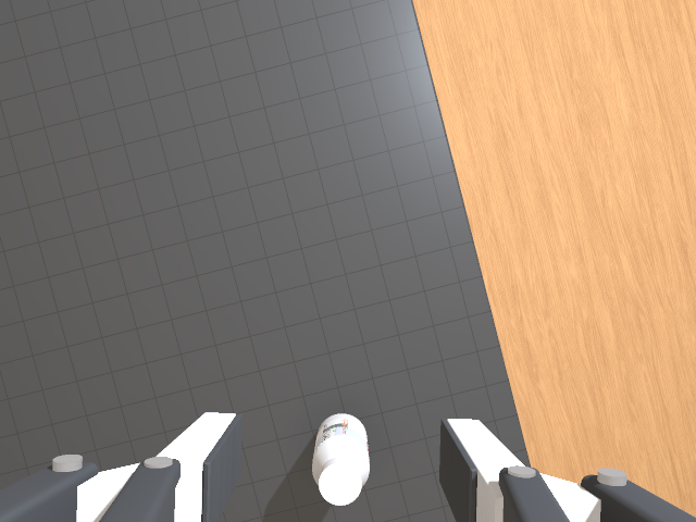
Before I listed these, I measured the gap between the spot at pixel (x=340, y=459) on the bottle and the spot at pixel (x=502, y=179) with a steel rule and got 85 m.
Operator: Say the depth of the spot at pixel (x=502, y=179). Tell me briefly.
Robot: The spot at pixel (x=502, y=179) sits about 119 cm away.
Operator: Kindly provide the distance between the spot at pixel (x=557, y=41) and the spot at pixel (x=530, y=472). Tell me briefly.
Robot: approx 121.8 cm
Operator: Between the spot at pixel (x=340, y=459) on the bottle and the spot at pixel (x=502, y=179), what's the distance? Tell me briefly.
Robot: 85 m can't be right. It looks like about 85 cm.
